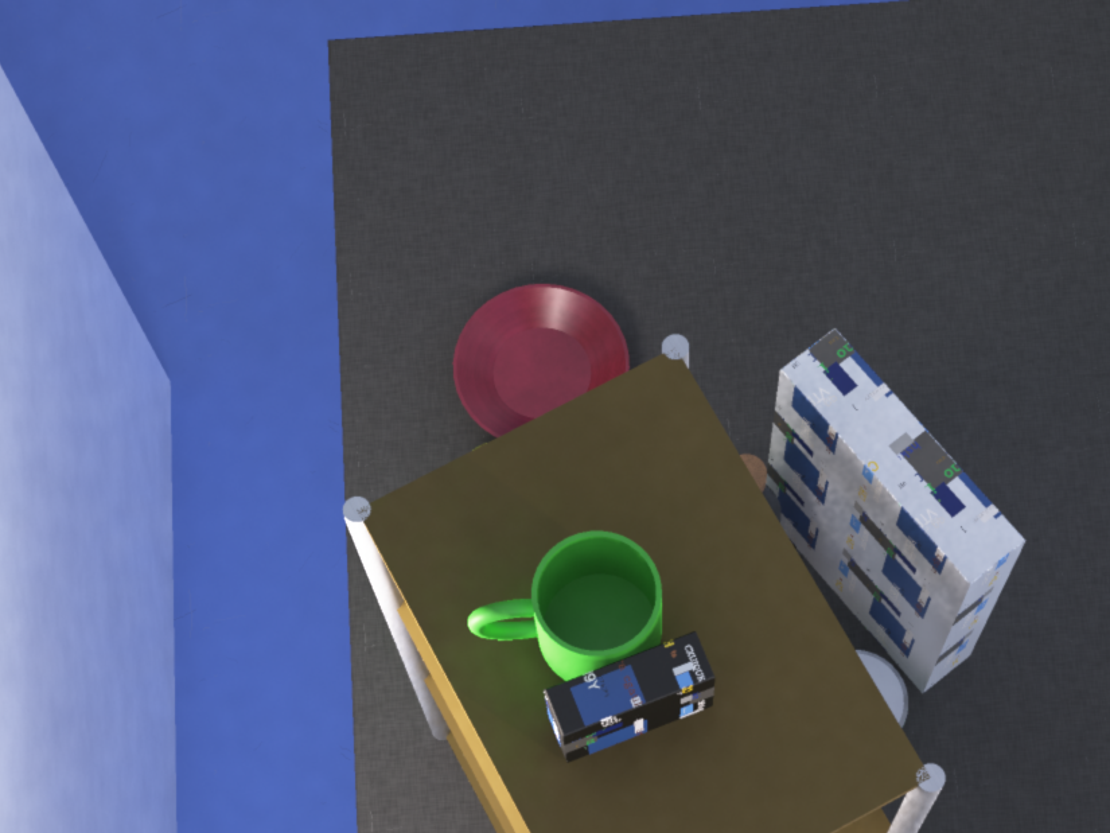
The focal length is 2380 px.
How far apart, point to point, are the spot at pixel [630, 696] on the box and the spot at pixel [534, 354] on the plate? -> 0.78 m.
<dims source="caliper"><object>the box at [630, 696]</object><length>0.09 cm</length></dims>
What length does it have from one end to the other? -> About 0.09 m, going by the photo. Is 0.09 cm a typo?
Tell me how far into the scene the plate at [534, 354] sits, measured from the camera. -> 2.01 m.
